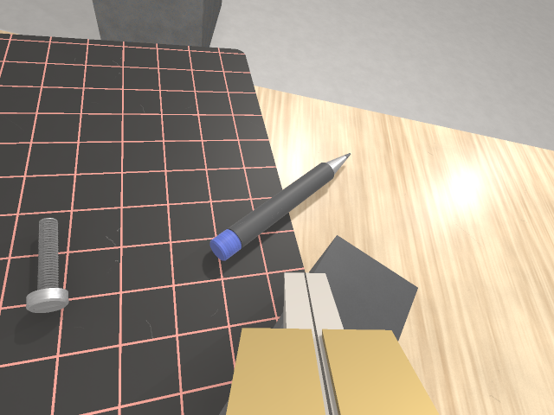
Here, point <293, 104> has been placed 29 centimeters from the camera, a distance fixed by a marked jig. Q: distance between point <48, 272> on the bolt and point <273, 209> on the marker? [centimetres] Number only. 12.1
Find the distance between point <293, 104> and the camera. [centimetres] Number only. 29
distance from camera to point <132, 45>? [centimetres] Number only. 28.6
